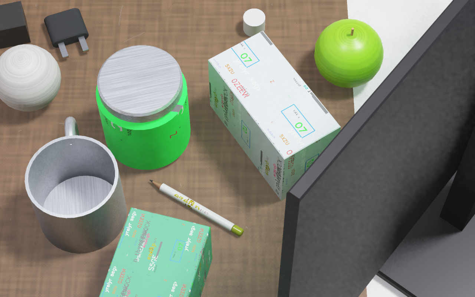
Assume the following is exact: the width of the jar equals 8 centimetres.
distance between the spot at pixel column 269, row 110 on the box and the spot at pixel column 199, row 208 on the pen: 12 centimetres
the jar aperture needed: 8 centimetres
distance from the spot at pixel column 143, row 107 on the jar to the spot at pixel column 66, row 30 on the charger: 19 centimetres
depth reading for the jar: 90 centimetres
